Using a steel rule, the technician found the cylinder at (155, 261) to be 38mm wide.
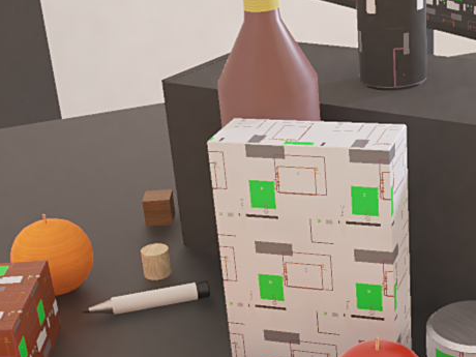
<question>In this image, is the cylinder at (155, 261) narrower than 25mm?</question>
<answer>Nope</answer>
